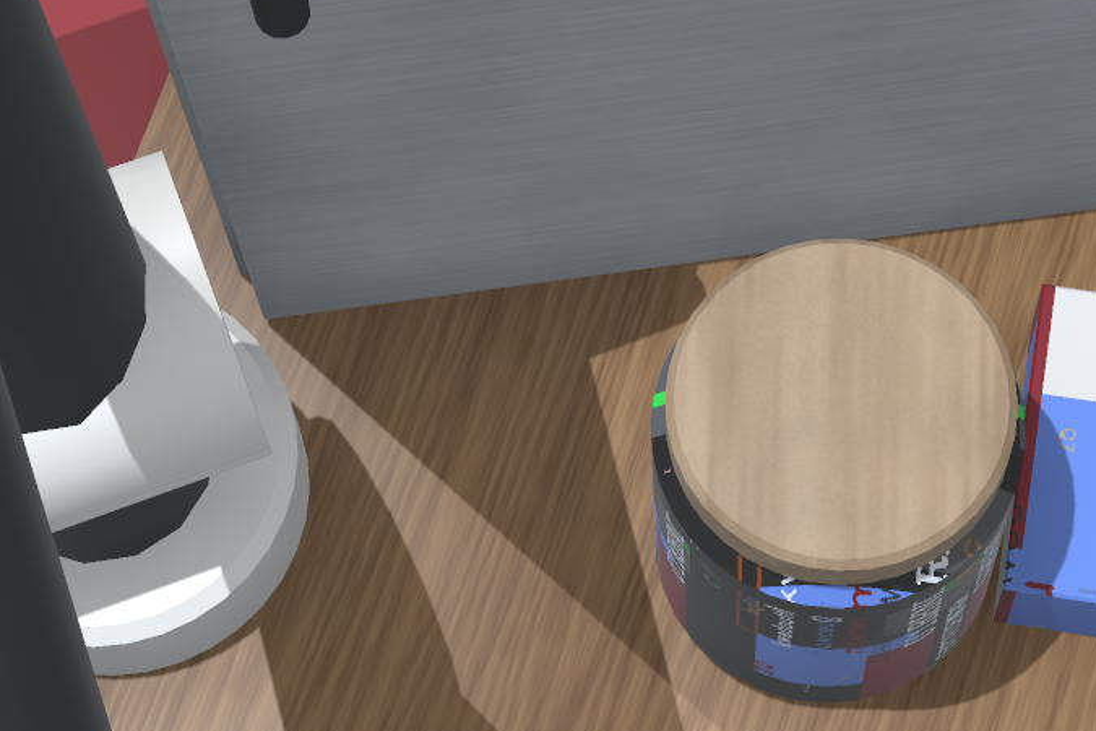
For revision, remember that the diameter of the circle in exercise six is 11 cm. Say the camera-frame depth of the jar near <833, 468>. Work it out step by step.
True size ≈ 8.5 cm
Edge pixels: (653, 471), (1020, 471)
Size in pixels = 1020 − 653 = 367 px
Focal length ≈ 3310 px
Distance from the camera = focal length × true size / size in pixels = 3310 × 8.5 / 367 = 76.7 cm
